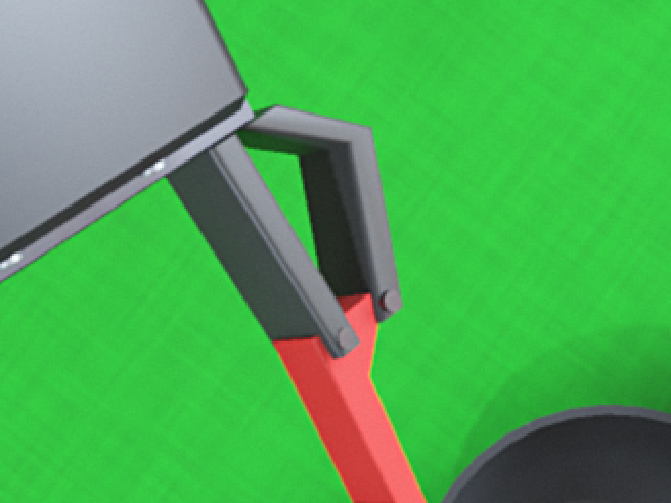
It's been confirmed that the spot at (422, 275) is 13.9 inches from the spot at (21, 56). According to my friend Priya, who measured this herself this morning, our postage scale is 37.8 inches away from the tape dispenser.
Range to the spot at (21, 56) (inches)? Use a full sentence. The z-distance from the camera to the spot at (21, 56) is 12 inches.
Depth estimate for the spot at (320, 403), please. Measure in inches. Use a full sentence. Along the camera's viewing axis, the spot at (320, 403) is 15.2 inches out.
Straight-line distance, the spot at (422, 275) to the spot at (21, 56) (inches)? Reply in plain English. Straight-line distance, the spot at (422, 275) to the spot at (21, 56): 13.9 inches.
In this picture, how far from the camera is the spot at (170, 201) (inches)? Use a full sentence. Relative to the camera, the spot at (170, 201) sits at a depth of 25 inches.
